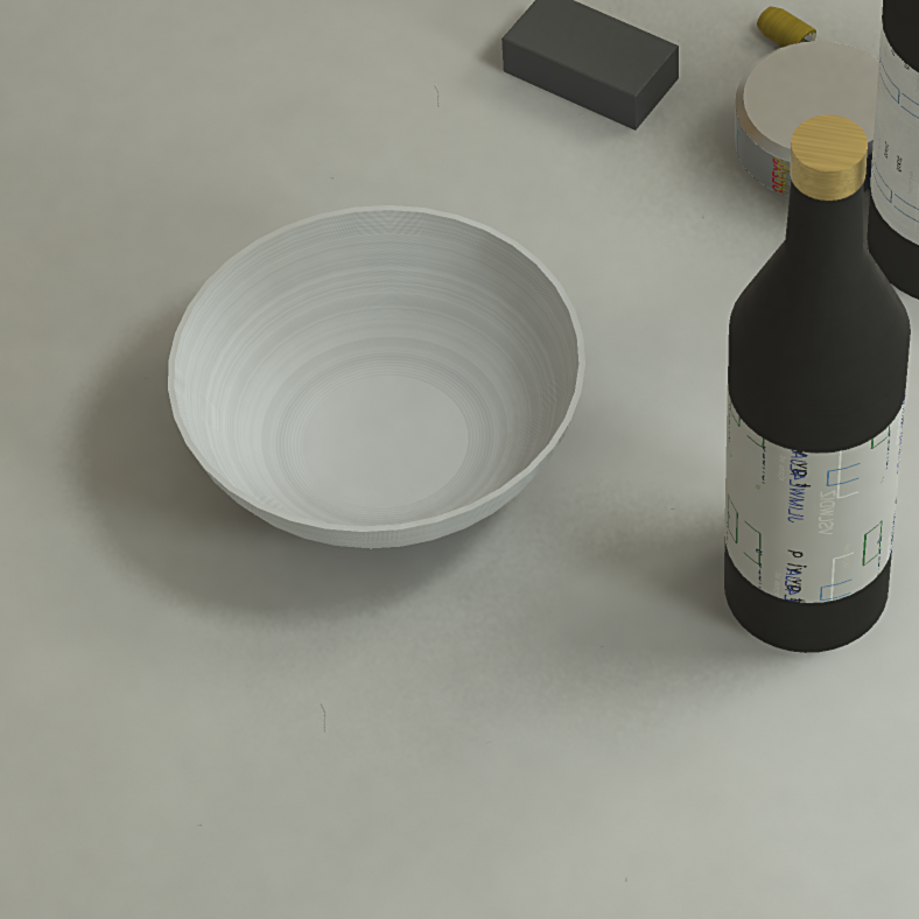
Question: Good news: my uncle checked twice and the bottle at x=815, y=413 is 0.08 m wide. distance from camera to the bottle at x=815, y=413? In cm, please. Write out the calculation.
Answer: True span ≈ 8.0 cm (given)
Endpoints: (728, 380), (905, 387)
Span in pixels = √((905 - 728)² + (387 - 380)²) = 177 px
Focal length ≈ 3440 px
Depth = focal length · true span / span in pixels = 3440 · 8.0 / 177 = 155.5 cm
